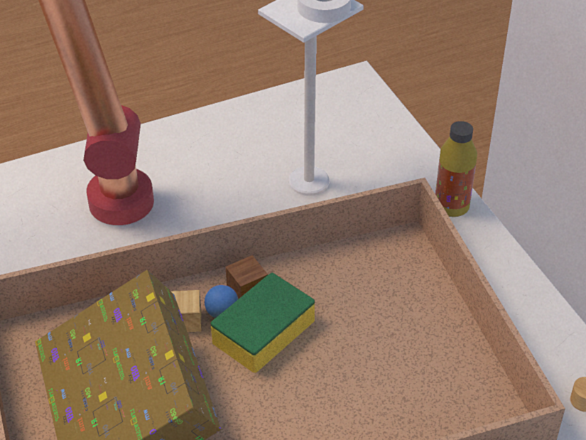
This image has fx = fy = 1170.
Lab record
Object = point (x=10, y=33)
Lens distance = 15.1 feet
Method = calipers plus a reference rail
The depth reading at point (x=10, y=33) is 15.1 feet.
